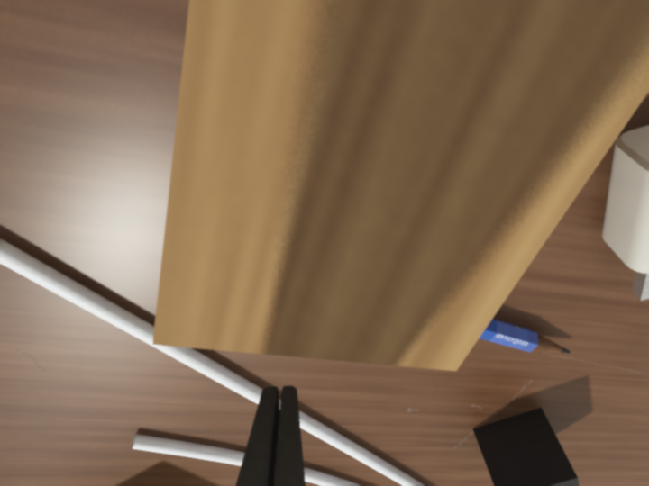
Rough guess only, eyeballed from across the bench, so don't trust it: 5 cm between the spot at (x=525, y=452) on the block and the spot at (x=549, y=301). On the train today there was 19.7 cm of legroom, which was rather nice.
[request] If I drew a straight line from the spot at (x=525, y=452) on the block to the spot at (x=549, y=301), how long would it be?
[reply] around 6.5 cm
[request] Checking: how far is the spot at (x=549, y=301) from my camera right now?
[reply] around 14.8 cm
